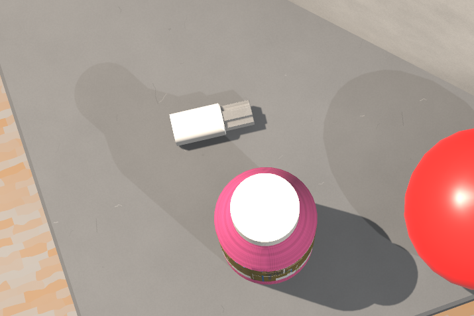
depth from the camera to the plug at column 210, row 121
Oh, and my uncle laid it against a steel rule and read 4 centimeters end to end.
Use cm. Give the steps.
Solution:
Physical span ≈ 4.0 cm (given)
Opposite edges: (173, 130), (251, 112)
Span in the image = √((251 − 173)² + (130 − 112)²) = 80 px
Focal length ≈ 1290 px
Distance = focal length × physical span ÷ span in the image = 1290 × 4.0 ÷ 80 = 64.5 cm
